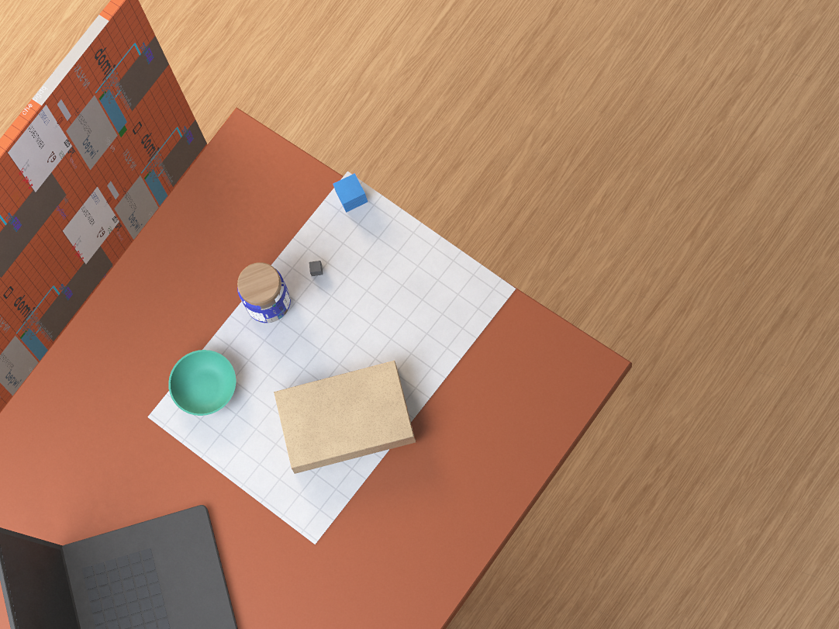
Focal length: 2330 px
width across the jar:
0.07 m
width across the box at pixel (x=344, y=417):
0.13 m
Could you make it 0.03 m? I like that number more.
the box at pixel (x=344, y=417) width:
0.13 m
